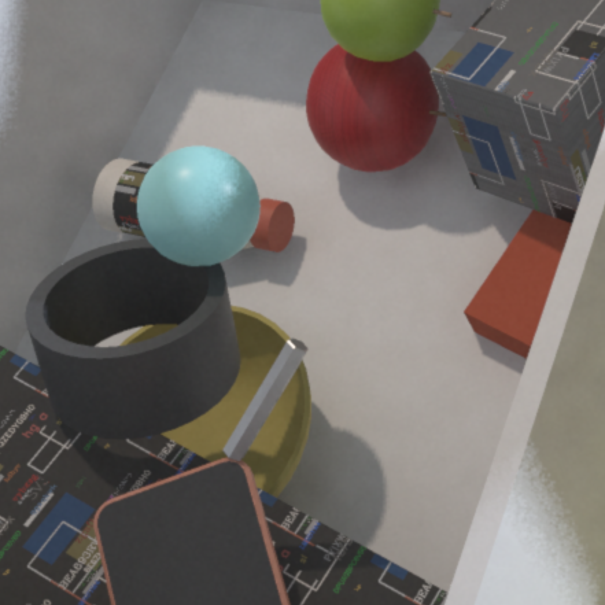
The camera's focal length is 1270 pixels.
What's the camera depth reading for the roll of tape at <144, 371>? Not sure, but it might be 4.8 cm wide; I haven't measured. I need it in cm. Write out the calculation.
True size ~ 8.7 cm
Edge pixels: (39, 362), (232, 314)
Size in the image = sqrt((232 - 39)**2 + (362 - 314)**2) = 199 px
Distance = focal length * true size / size in the image = 1270 * 8.7 / 199 = 55.5 cm
